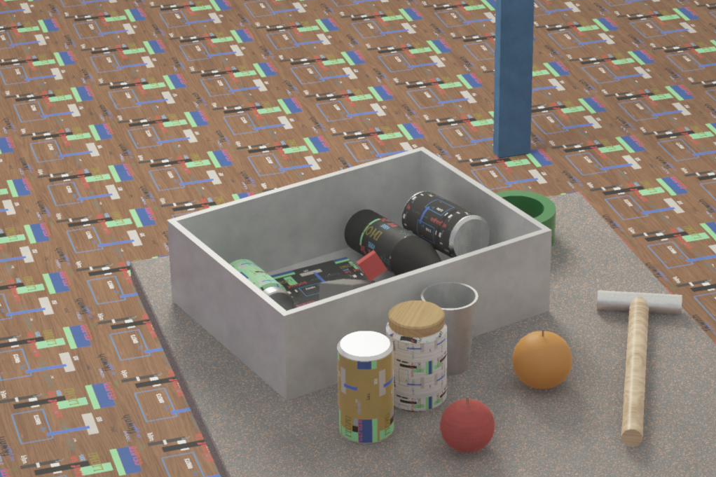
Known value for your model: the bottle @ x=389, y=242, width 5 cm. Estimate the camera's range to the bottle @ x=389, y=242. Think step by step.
Physical span = 5.0 cm, as given
Opposite edges: (382, 262), (402, 228)
Span in the image = √((402 − 382)² + (262 − 228)²) = 39 px
Focal length ≈ 2180 px
Distance from the camera = focal length × physical span / span in the image = 2180 × 5.0 / 39 = 279.5 cm
